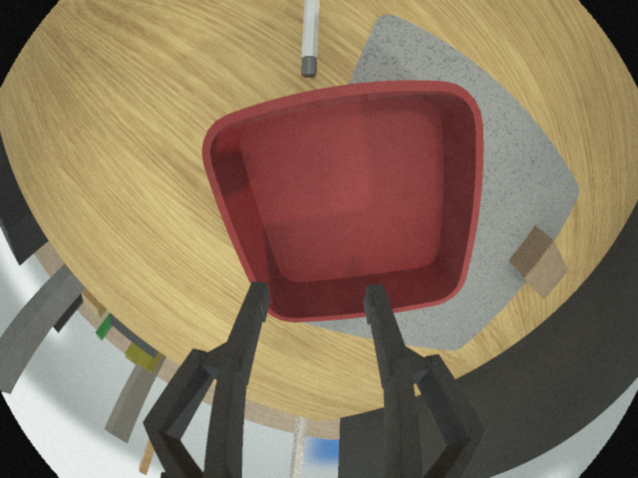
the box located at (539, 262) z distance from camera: 0.129 metres
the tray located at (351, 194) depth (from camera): 0.145 metres
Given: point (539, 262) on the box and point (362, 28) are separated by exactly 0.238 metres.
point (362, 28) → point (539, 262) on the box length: 0.238 metres
